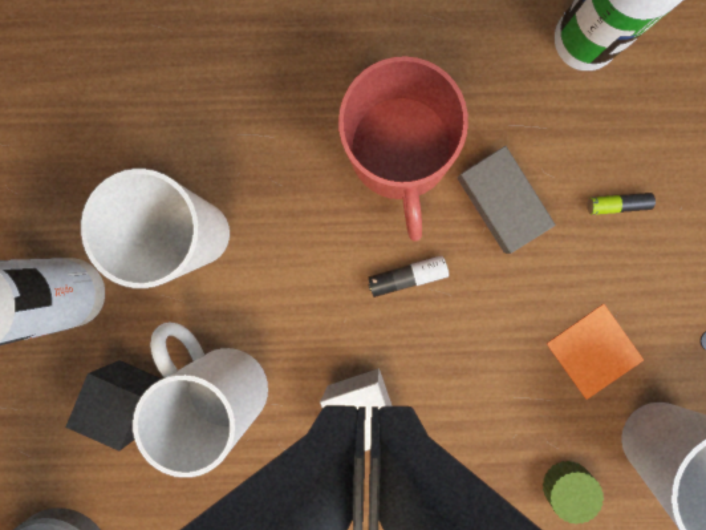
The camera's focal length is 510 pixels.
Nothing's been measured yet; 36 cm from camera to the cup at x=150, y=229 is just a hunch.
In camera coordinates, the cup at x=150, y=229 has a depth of 42 cm.
